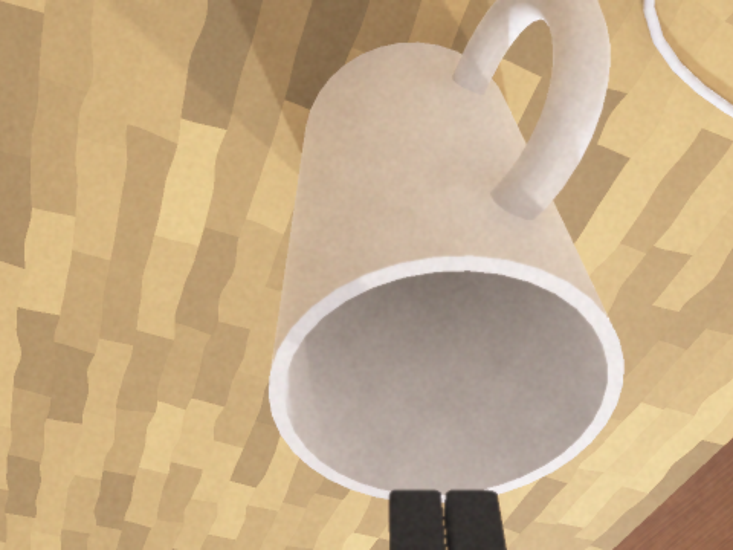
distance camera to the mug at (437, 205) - 12.1 cm.
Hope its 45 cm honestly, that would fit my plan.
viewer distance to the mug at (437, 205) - 12.1 cm.
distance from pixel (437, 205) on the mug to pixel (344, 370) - 6.3 cm.
